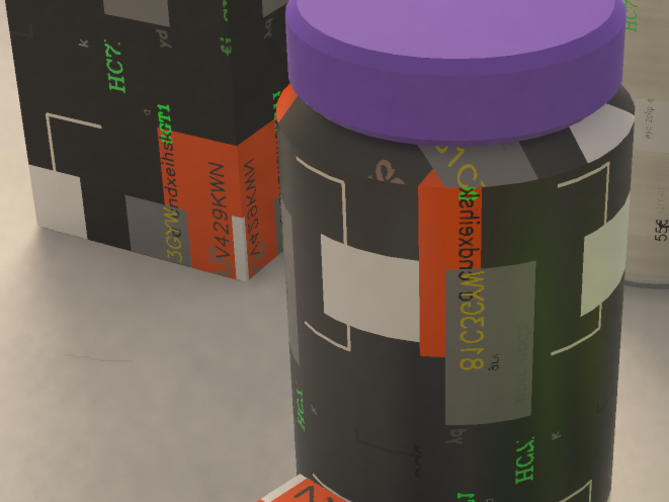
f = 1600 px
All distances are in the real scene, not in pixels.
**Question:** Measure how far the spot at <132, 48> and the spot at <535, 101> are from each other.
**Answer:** around 8.3 inches

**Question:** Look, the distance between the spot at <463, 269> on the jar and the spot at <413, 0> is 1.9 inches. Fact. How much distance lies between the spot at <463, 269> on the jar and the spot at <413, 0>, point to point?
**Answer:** 1.9 inches

